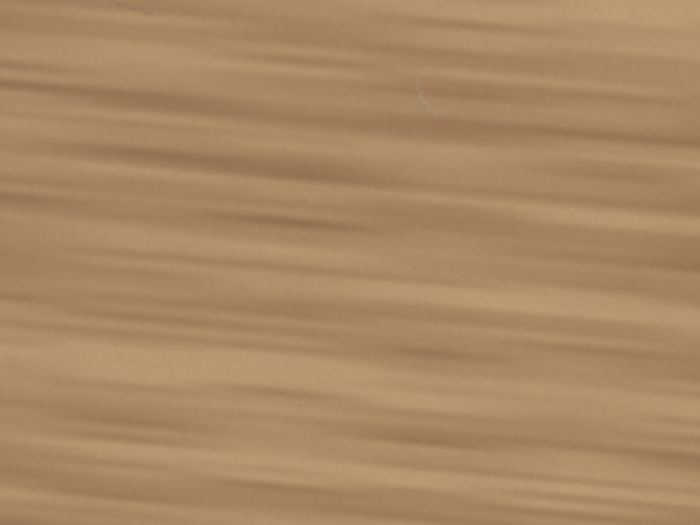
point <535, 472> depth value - 128 millimetres
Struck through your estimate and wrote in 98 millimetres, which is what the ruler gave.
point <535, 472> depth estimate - 98 millimetres
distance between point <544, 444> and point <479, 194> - 26 millimetres
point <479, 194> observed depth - 97 millimetres
